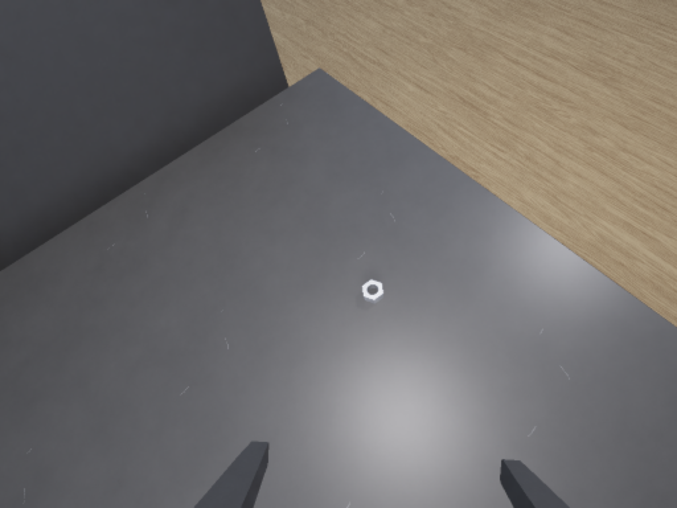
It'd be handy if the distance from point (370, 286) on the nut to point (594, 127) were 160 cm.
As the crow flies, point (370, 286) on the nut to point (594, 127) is 161.7 cm.
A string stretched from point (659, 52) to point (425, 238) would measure 199.7 cm.
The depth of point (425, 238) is 44.1 cm.
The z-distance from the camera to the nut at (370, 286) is 41.8 cm.
